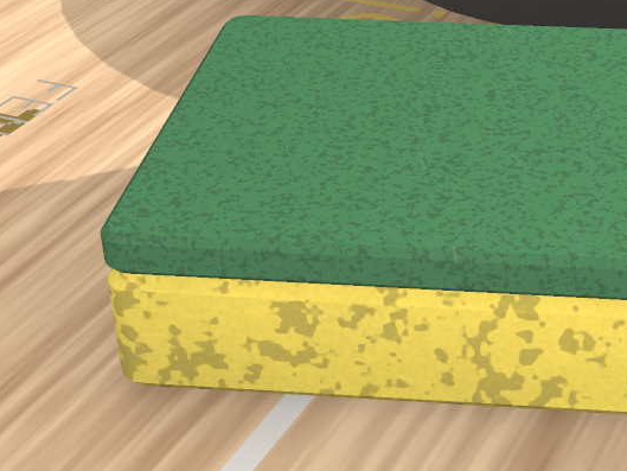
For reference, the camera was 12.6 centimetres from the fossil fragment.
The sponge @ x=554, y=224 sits 18.2 centimetres from the camera.
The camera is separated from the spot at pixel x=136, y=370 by 19.6 centimetres.
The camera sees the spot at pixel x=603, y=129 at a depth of 20.3 centimetres.
